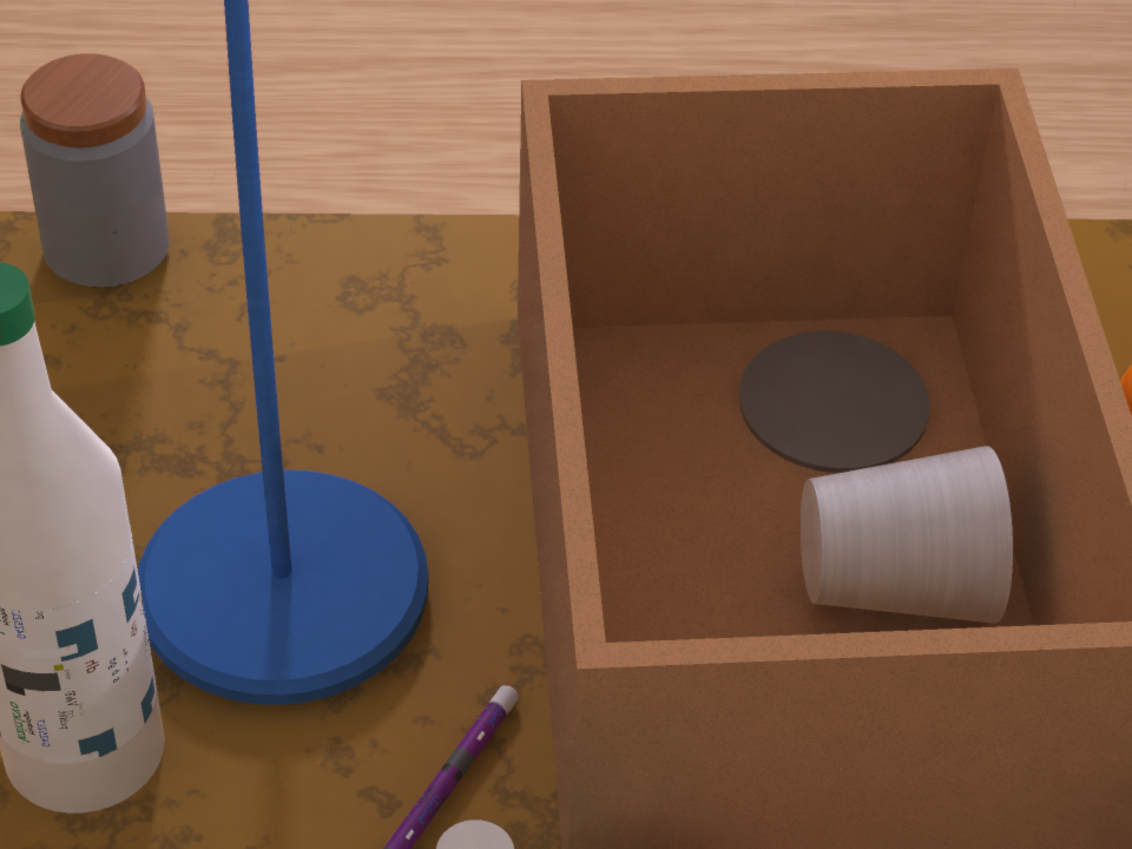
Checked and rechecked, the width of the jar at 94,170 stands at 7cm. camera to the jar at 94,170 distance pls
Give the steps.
Real span = 7.0 cm (given)
Edges: (30, 181), (158, 159)
Span in the image = sqrt((158 - 30)^2 + (181 - 159)^2) = 130 px
Focal length ≈ 2360 px
Depth = focal length * real span / span in the image = 2360 * 7.0 / 130 = 127.1 cm
